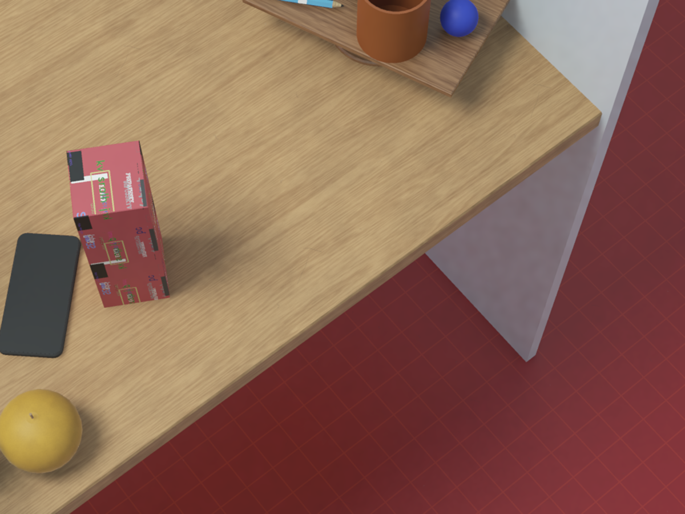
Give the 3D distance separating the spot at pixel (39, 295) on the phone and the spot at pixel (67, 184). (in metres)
about 0.14 metres
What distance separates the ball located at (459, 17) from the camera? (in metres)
about 1.53 metres
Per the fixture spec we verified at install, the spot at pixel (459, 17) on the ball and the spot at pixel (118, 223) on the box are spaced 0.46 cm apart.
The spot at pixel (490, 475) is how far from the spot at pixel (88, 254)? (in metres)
about 0.99 metres
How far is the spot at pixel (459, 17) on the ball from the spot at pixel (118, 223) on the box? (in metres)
It looks closer to 0.46 metres, so I'd double-check that 0.46 cm.
